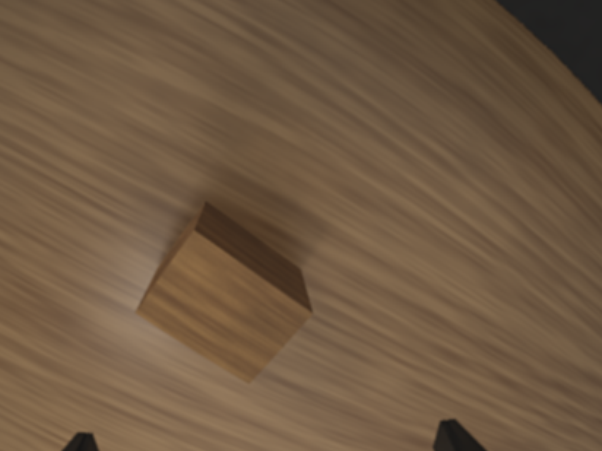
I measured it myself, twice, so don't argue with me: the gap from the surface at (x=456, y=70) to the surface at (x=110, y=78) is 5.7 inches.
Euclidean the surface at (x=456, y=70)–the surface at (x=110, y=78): 5.7 inches
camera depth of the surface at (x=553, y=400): 9.6 inches
